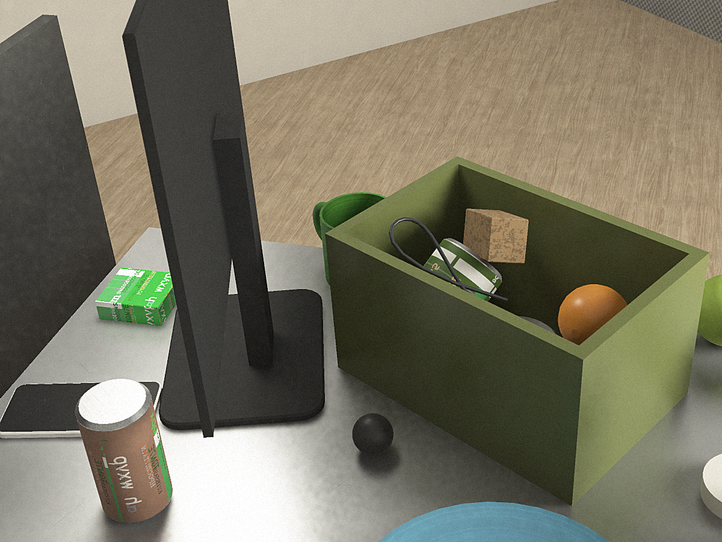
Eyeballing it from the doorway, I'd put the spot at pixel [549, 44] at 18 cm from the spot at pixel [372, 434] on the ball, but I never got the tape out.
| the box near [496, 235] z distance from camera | 99 cm |
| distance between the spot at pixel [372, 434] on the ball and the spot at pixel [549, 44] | 343 cm |
